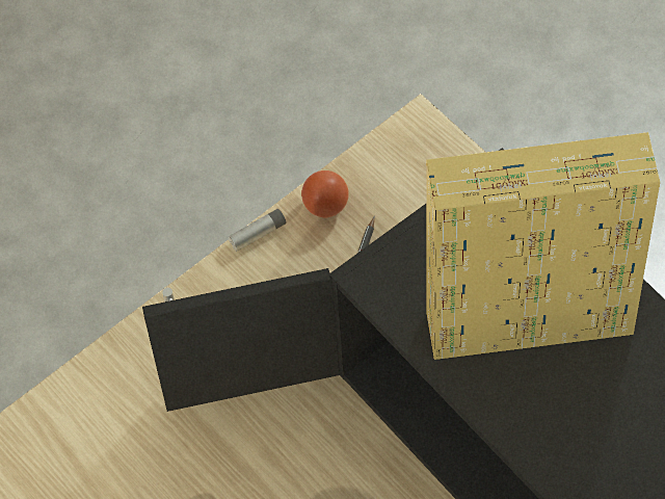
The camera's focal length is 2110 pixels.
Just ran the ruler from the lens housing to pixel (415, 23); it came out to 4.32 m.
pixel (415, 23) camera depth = 4.32 m
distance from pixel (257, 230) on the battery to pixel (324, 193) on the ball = 0.12 m
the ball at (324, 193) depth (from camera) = 3.11 m
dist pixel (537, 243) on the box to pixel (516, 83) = 1.78 m
